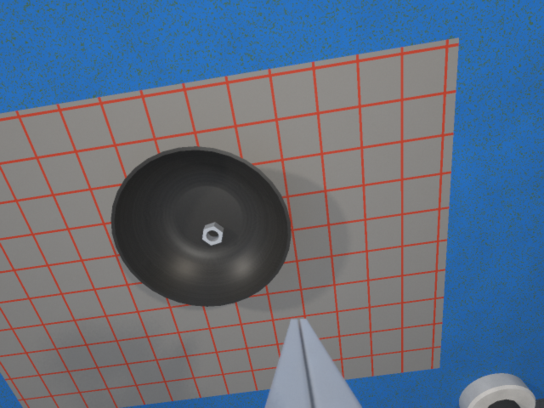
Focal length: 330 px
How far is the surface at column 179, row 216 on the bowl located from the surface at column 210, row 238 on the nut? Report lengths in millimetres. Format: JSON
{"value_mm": 38}
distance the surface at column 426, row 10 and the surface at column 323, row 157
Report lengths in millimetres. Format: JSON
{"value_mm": 146}
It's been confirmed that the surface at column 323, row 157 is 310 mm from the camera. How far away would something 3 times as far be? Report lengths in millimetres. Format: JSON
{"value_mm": 930}
